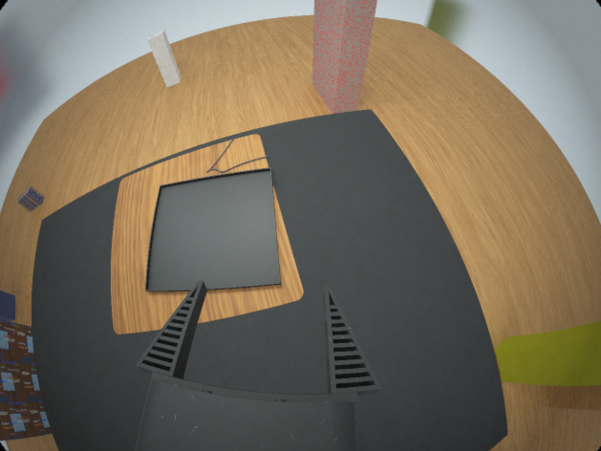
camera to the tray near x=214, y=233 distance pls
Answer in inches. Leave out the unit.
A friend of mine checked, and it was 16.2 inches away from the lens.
16.2
